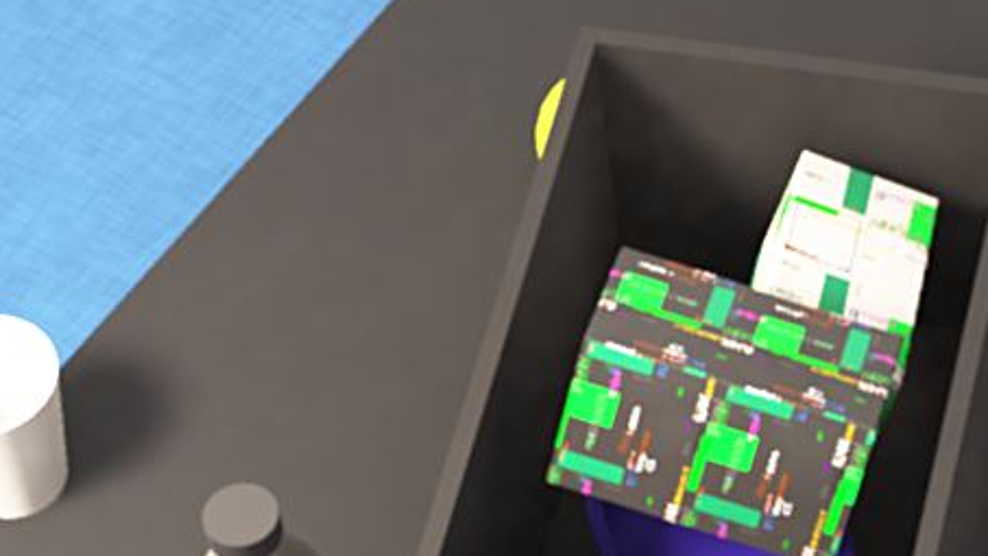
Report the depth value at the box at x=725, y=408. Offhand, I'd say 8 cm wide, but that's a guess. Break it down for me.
Actual size ≈ 11.9 cm
Edges: (579, 362), (866, 453)
Size in the image = sqrt((866 - 579)^2 + (453 - 362)^2) = 301 px
Focal length ≈ 3890 px
Distance = focal length * actual size / size in the image = 3890 * 11.9 / 301 = 153.8 cm
